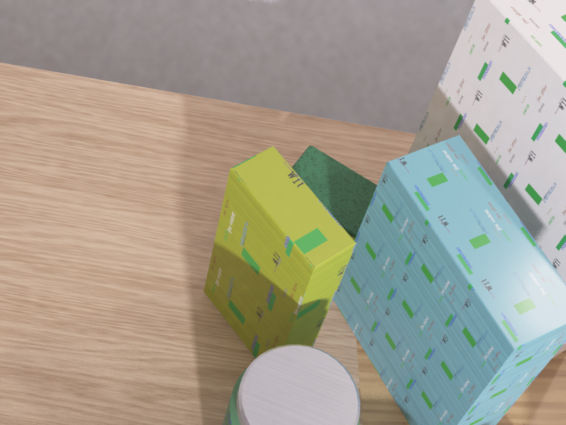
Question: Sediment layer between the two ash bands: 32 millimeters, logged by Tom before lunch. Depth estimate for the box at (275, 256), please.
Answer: ~797 millimeters

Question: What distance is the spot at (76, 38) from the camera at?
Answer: ~1383 millimeters

